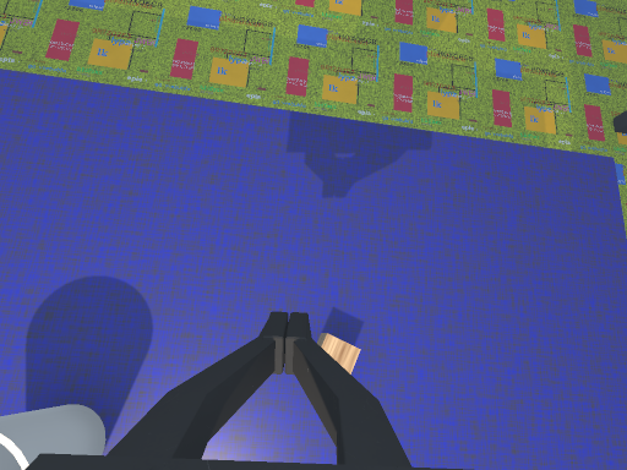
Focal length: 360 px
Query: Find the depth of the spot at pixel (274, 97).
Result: 1.049 metres
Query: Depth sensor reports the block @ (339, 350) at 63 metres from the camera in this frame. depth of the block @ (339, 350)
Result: About 0.259 metres, going by the photo. Is 63 metres a typo?
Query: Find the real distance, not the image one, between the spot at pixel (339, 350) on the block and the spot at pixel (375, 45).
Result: 1.133 metres
